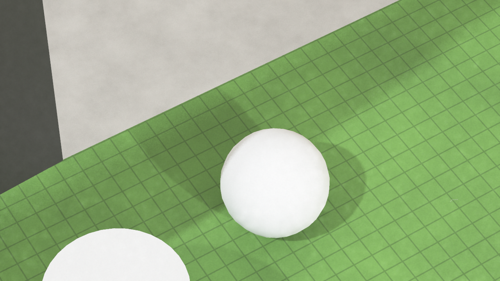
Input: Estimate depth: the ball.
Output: 629 mm.
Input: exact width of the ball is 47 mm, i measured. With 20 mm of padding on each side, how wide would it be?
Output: 87 mm.
